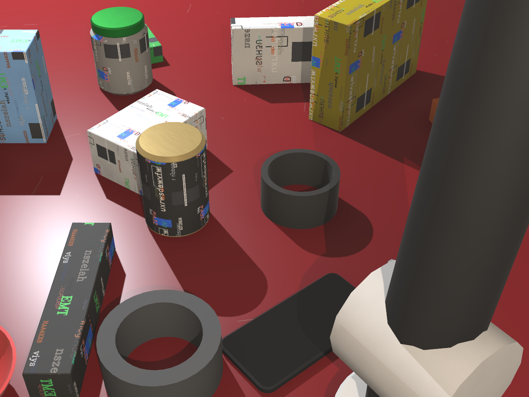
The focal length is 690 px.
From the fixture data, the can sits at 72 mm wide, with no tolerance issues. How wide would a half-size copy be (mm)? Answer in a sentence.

That would be 36 mm.

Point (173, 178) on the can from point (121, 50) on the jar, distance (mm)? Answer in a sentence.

The 3D distance between point (173, 178) on the can and point (121, 50) on the jar comes to 328 mm.

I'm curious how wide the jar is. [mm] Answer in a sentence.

The width of the jar is 79 mm.

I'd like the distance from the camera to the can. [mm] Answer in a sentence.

Along the camera's viewing axis, the can is 721 mm out.

